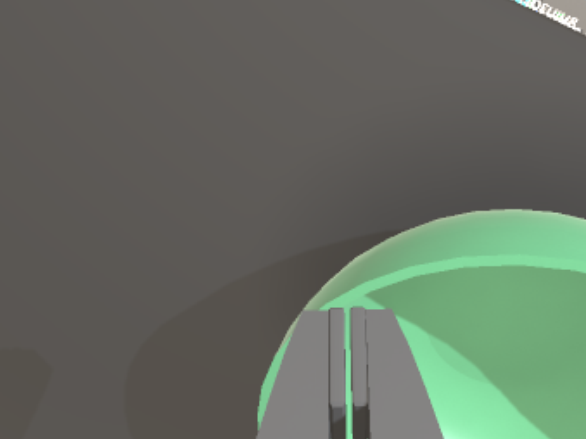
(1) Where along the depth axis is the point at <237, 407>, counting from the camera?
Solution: about 313 mm
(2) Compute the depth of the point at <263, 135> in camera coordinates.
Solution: about 236 mm
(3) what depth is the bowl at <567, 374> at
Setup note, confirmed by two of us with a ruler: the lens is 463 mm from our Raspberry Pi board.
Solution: about 257 mm
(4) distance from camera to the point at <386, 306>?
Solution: about 253 mm
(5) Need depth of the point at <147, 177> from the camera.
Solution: about 256 mm
